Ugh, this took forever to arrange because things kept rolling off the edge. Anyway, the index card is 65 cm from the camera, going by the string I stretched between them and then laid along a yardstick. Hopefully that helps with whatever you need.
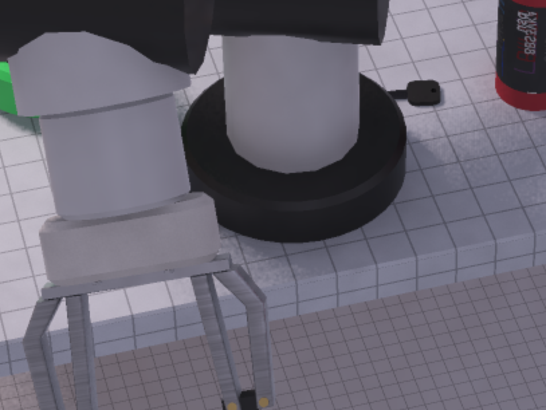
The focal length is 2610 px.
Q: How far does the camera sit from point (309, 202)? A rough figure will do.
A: about 157 cm
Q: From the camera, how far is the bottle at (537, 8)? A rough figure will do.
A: about 161 cm
